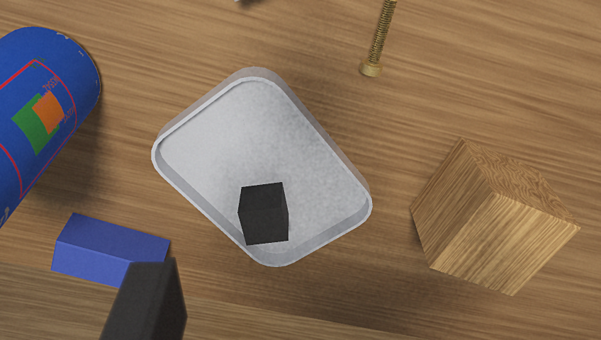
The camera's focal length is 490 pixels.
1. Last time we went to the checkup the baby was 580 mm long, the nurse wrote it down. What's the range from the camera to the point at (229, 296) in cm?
35.6
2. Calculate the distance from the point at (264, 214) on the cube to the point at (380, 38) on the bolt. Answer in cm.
11.4
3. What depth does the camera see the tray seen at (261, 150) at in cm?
28.5
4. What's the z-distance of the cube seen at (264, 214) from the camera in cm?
27.8
